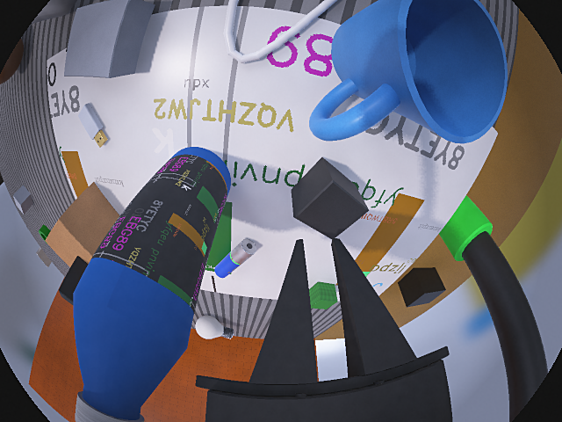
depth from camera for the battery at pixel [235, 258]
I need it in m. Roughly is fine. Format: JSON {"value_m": 0.19}
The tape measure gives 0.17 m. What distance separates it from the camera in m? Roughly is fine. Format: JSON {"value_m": 0.17}
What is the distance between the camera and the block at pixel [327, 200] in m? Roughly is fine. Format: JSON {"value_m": 0.11}
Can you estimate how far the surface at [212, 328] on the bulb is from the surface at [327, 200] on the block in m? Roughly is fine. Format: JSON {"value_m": 0.32}
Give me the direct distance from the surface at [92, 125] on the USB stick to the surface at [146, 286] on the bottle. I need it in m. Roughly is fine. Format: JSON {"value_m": 0.14}
